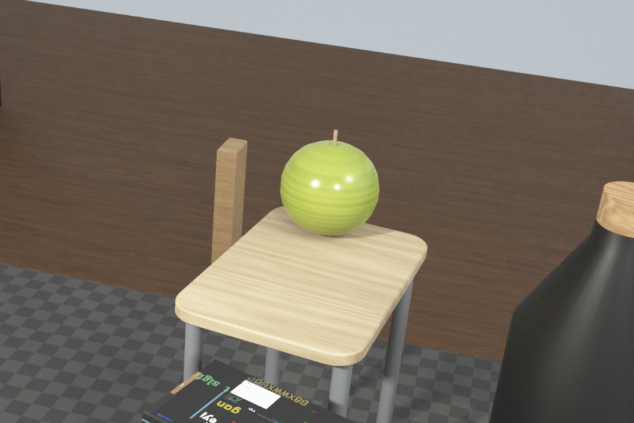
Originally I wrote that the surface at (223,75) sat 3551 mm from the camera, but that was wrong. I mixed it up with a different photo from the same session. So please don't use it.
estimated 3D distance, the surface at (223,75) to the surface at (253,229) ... 3510 mm
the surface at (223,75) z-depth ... 4021 mm
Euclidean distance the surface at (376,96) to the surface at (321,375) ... 3224 mm
